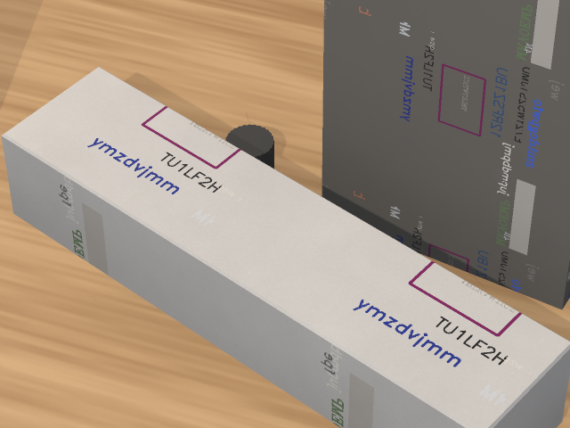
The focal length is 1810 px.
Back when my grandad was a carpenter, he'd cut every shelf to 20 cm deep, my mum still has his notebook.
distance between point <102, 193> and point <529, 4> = 16 cm
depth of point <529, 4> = 53 cm
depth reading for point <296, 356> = 57 cm
